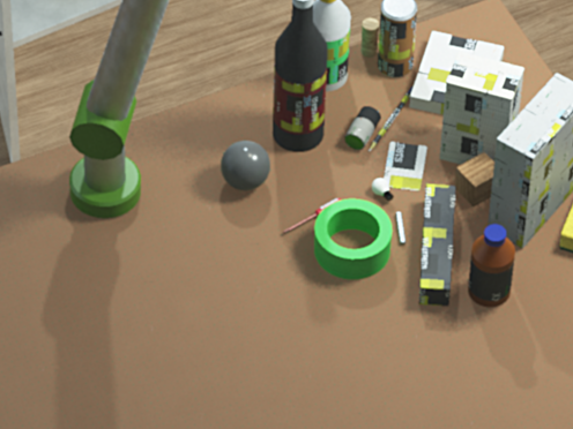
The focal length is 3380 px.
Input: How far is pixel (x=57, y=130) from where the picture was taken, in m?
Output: That's 5.87 metres.
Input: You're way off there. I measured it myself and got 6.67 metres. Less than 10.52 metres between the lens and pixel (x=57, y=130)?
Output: yes
